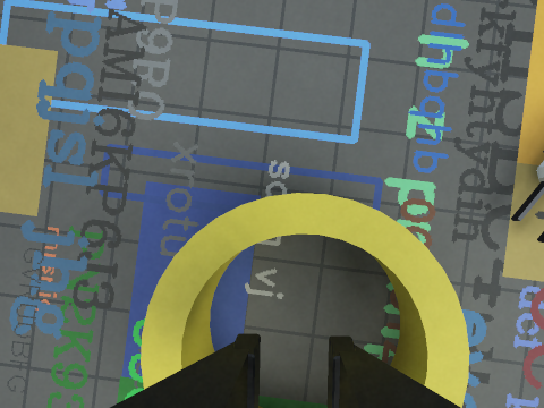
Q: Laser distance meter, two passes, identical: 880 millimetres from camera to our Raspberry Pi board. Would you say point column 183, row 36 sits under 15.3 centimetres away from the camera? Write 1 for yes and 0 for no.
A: 0
